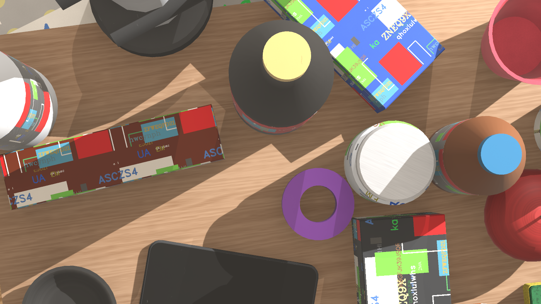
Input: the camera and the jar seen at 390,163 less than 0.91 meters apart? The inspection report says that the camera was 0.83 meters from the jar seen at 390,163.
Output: yes
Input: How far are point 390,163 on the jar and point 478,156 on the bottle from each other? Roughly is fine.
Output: 0.08 meters
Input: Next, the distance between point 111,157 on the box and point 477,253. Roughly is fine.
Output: 0.29 meters
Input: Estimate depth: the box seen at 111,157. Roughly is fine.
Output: 0.88 meters
